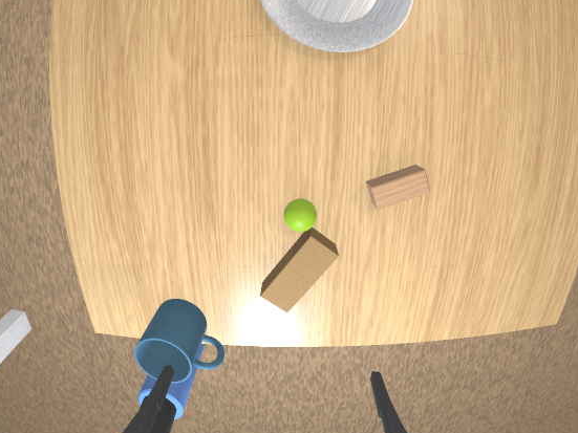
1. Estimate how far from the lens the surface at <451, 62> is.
approximately 36 cm
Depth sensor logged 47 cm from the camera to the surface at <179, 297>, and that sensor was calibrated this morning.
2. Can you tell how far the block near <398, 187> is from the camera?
approximately 38 cm
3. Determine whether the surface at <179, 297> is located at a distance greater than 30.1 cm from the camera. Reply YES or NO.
YES
